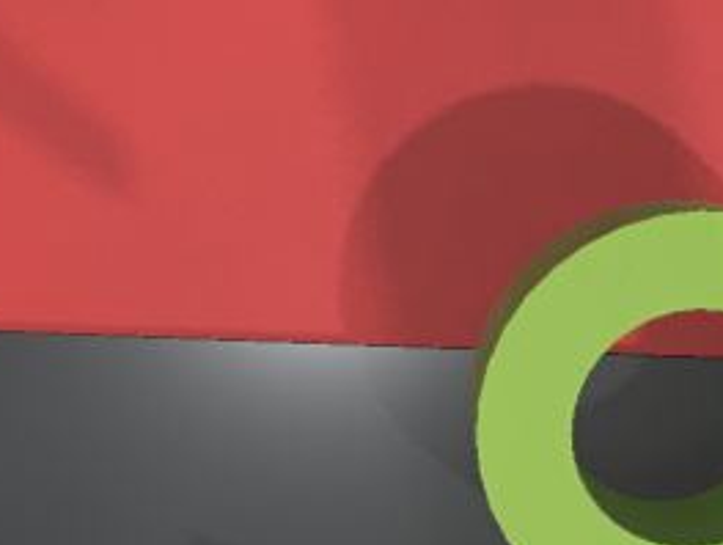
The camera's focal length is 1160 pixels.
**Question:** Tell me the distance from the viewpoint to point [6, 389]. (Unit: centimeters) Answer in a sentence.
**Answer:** The distance from the camera to point [6, 389] is 17 cm.

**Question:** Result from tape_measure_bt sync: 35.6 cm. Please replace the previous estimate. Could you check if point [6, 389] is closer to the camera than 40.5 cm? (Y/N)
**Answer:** Y

